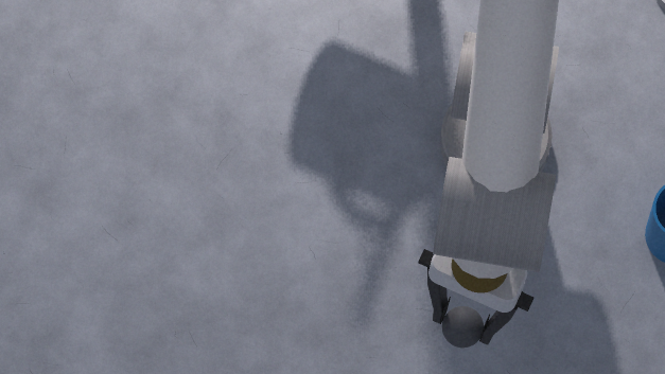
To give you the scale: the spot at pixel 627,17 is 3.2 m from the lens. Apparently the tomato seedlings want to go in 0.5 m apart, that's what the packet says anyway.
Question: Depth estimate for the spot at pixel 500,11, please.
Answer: roughly 2.6 m

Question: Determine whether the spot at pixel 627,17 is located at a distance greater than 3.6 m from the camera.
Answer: no

